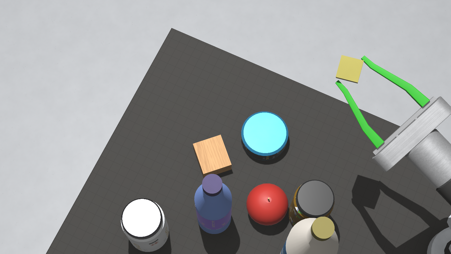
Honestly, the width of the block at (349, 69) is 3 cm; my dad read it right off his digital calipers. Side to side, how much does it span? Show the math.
Physical span = 3.0 cm (from the question)
No estimate is needed, so the answer is 3.0 cm.
